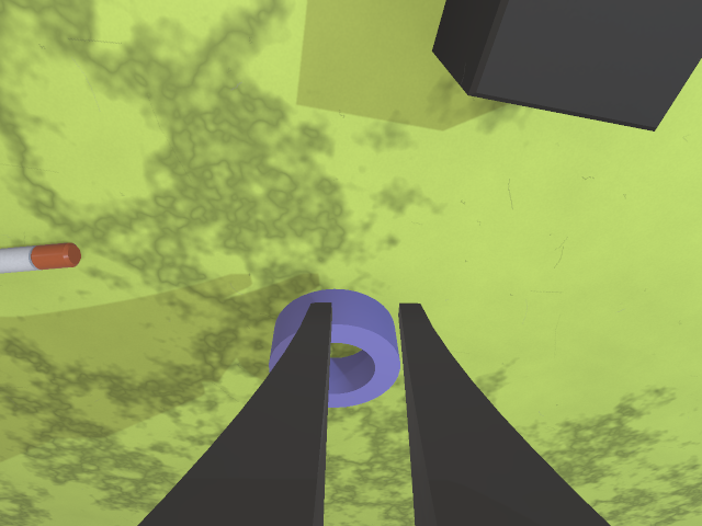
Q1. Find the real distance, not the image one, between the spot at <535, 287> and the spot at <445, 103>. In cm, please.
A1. Looks like 8.6 cm.

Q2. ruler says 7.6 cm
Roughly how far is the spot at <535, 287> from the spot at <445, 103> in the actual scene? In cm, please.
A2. 7.6 cm

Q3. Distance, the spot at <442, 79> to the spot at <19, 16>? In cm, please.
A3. Straight line: 9.8 cm.

